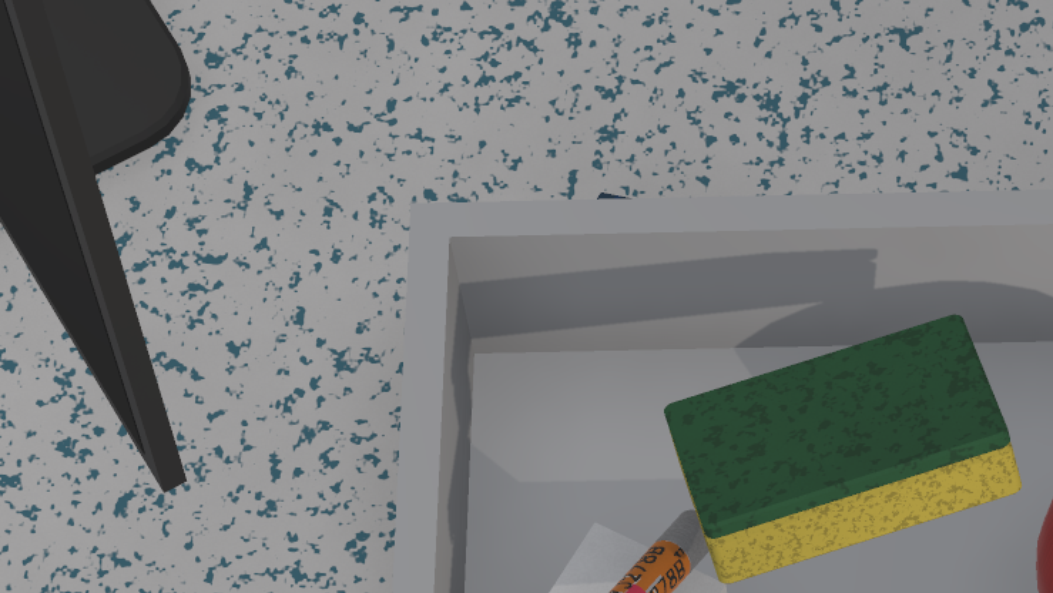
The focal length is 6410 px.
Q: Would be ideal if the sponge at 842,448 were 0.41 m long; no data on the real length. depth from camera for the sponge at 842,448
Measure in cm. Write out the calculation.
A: Actual size: about 9.7 cm
Endpoints: (691, 496), (995, 400)
Apparent size = sqrt((995 - 691)^2 + (496 - 400)^2) = 319 px
Distance from the camera = focal length * actual size / apparent size = 6410 * 9.7 / 319 = 194.9 cm
